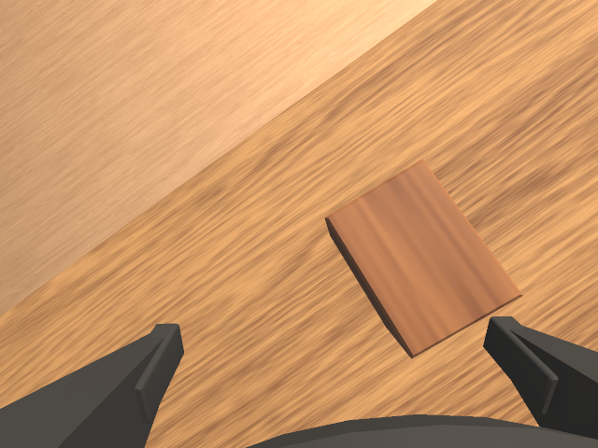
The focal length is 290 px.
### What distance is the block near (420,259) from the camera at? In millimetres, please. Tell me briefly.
About 92 millimetres.

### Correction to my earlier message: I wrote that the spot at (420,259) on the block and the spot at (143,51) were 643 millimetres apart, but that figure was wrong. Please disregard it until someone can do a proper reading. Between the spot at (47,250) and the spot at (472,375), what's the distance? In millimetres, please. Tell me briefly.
Somewhere around 1109 millimetres.

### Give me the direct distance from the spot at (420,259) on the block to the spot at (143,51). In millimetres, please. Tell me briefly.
Close to 1148 millimetres.

